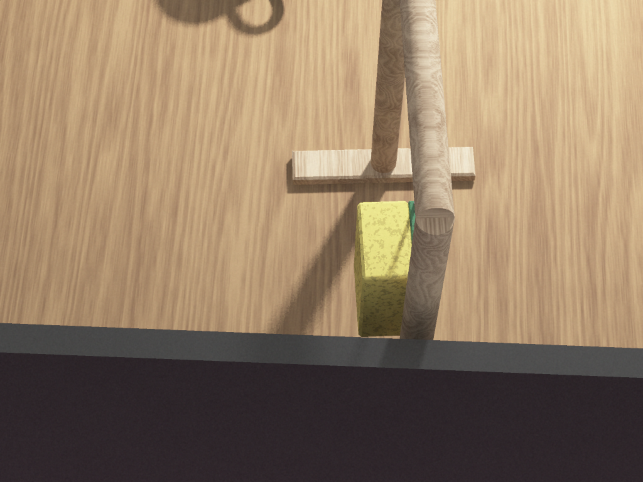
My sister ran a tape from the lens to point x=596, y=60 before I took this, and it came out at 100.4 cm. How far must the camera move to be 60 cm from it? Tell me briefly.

It works out to 40.4 cm.

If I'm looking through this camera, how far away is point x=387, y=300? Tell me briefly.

The depth is 72.3 cm.

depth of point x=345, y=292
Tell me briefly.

It's 91.7 cm away.

